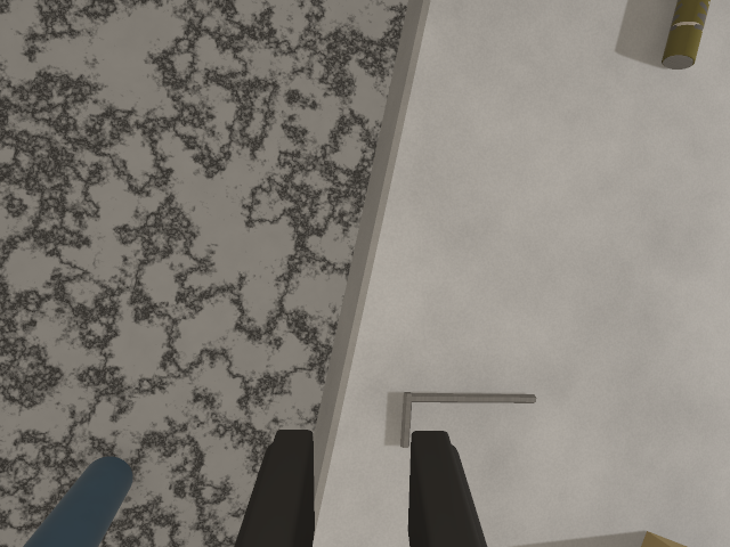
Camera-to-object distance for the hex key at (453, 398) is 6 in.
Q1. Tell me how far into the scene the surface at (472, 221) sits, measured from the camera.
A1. 6.1 in

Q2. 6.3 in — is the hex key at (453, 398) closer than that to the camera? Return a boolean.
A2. true

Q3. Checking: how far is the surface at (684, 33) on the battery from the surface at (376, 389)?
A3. 5.8 in

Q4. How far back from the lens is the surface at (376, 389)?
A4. 5.9 in

